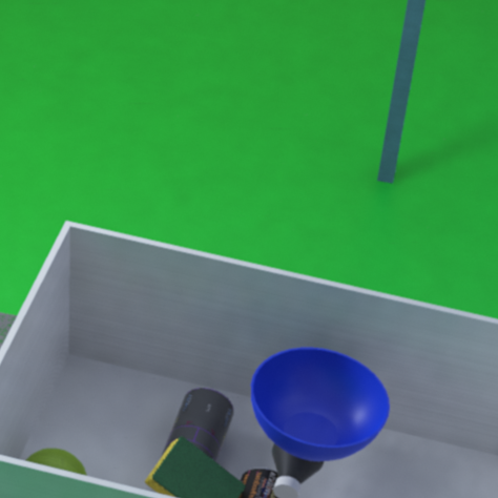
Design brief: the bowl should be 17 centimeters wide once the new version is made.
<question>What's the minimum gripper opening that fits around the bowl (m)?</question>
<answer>0.16 meters.</answer>
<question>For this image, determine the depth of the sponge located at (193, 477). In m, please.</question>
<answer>2.08 meters.</answer>
